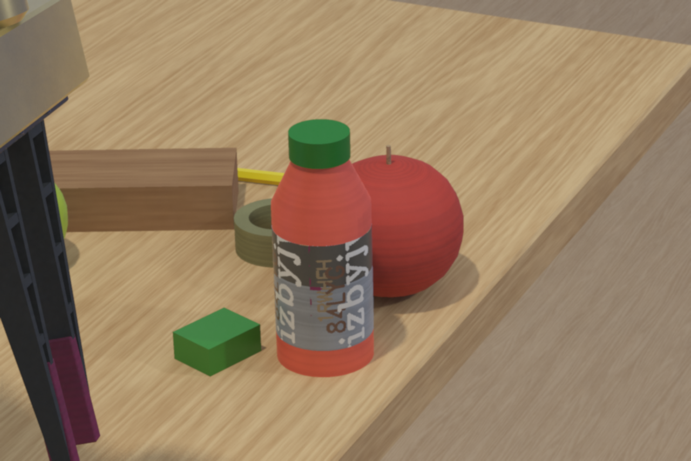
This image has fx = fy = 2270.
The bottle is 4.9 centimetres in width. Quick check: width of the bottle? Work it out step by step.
Actual span = 4.9 cm (your figure)
No estimate is needed, so the answer is 4.9 cm.
